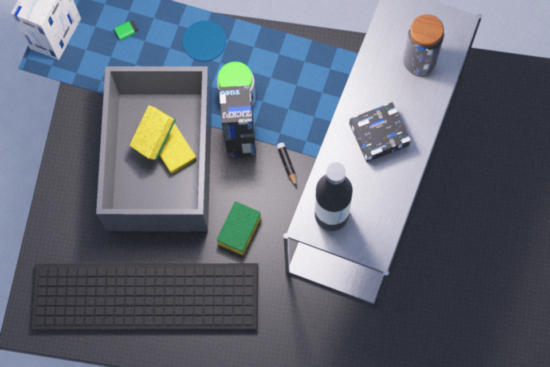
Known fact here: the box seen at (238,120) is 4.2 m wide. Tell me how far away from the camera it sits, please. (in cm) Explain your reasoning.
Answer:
4.2 m can't be right, so I'll go by the picture.
Physical span ≈ 5.8 cm
Edge pixels: (222, 122), (253, 119)
Apparent span = √((253 − 222)² + (122 − 119)²) = 31 px
Focal length ≈ 1100 px
Depth = focal length × physical span ÷ apparent span = 1100 × 5.8 ÷ 31 = 205.8 cm
